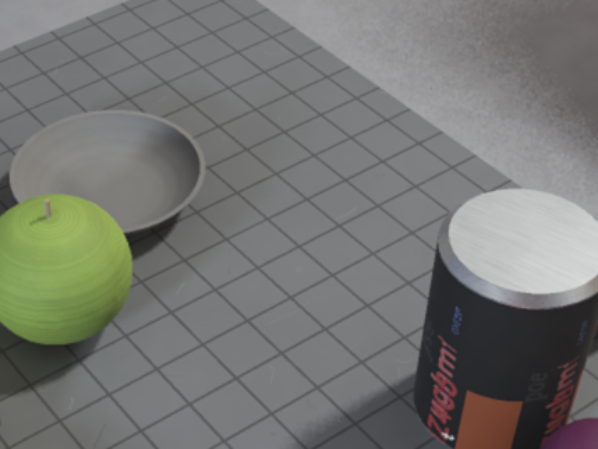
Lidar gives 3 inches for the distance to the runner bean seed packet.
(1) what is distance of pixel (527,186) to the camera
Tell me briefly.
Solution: About 76 inches from the camera.
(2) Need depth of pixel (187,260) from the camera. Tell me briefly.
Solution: Roughly 27 inches from the viewpoint.
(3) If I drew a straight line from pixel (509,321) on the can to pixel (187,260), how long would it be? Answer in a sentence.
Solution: I get 9 inches.
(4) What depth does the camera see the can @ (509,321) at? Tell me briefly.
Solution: Roughly 21 inches from the viewpoint.
